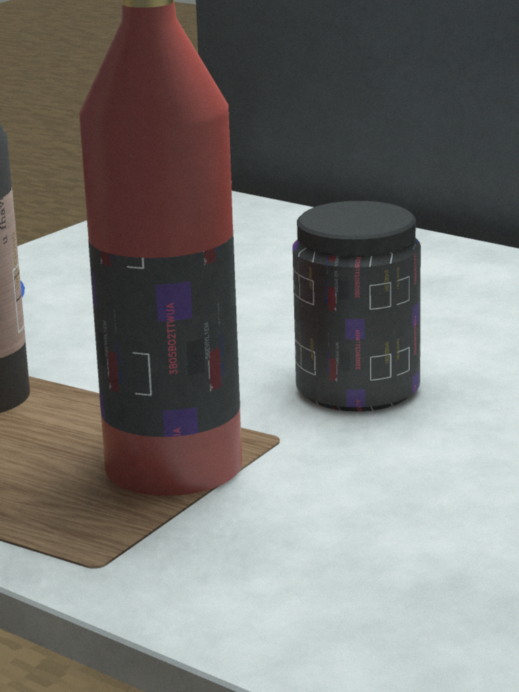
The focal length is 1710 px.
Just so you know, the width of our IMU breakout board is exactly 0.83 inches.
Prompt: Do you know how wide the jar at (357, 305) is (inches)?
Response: 3.4 inches

